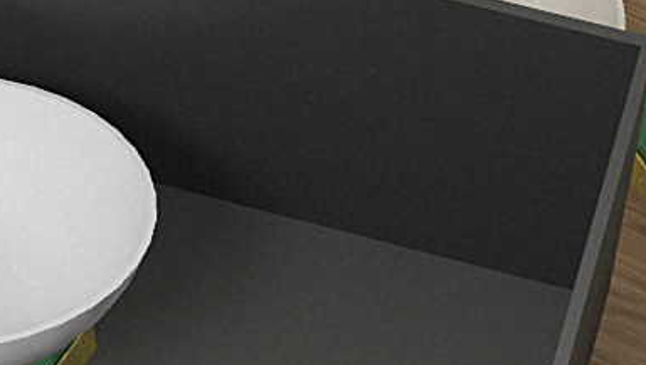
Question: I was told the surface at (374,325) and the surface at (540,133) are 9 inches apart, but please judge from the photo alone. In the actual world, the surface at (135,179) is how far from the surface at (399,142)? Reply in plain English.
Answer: As the crow flies, the surface at (135,179) to the surface at (399,142) is 4.5 inches.

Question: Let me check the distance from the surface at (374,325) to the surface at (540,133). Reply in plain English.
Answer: In the real scene, the surface at (374,325) and the surface at (540,133) are separated by 5.9 inches, point to point.

